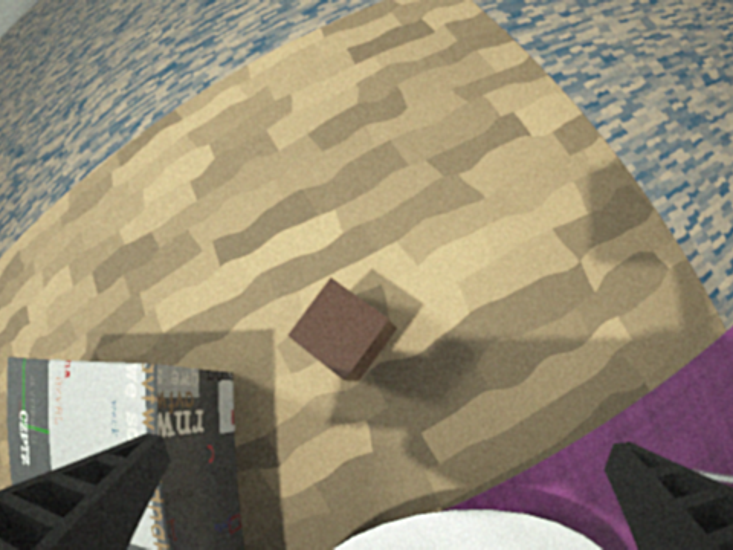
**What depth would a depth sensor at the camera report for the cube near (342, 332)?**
14.3 centimetres

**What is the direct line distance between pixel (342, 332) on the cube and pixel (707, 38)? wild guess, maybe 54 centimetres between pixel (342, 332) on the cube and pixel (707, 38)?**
205.8 centimetres

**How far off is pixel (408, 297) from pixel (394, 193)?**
4.8 centimetres

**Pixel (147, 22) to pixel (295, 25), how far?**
100 centimetres

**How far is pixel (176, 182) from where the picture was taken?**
20.9 centimetres

